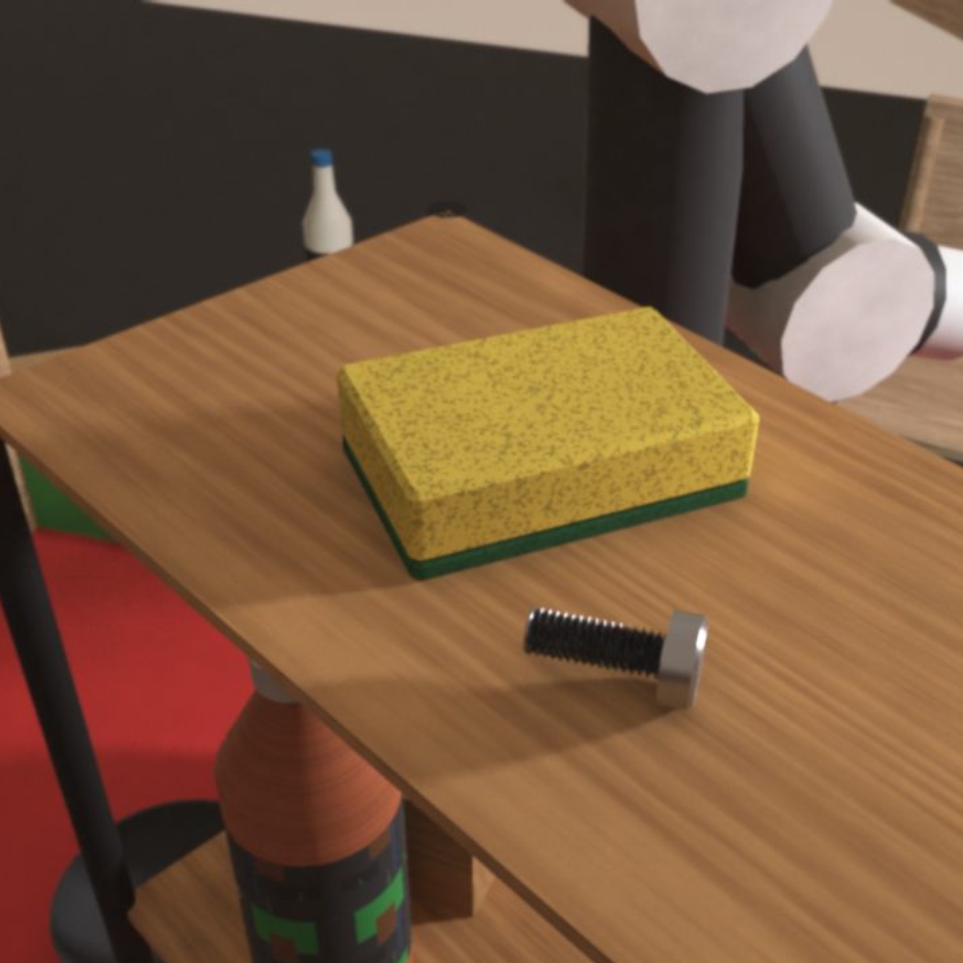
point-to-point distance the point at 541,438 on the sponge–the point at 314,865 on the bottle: 196mm
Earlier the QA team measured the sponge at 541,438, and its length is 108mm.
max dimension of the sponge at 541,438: 108mm
